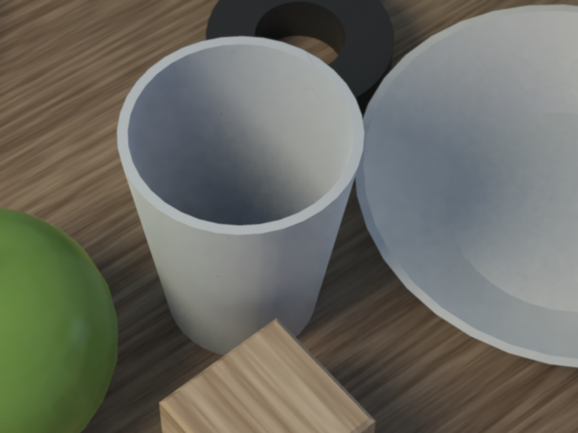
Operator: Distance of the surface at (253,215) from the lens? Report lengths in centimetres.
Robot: 53.3
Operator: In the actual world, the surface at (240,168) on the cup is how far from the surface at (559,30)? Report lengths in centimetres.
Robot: 13.3
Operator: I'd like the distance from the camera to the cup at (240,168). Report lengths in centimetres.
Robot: 51.6
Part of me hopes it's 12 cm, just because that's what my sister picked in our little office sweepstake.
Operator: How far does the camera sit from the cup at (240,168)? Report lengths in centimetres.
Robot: 51.6
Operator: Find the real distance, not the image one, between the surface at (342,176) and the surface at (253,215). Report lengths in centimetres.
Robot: 8.9
